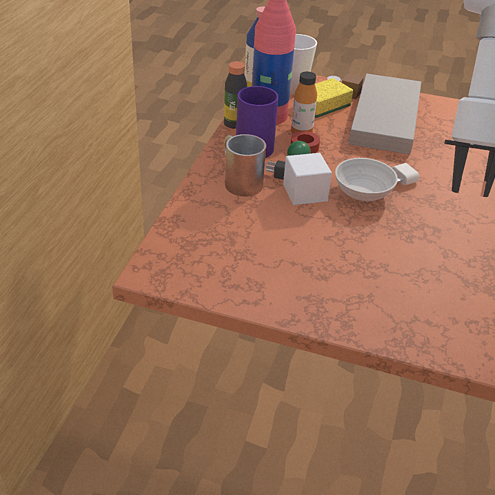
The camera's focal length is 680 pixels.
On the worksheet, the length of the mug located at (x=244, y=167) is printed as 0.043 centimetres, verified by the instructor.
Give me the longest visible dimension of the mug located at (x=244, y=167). 0.043 centimetres can't be right. It looks like about 10.6 centimetres.
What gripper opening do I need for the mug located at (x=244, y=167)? 6.4 centimetres
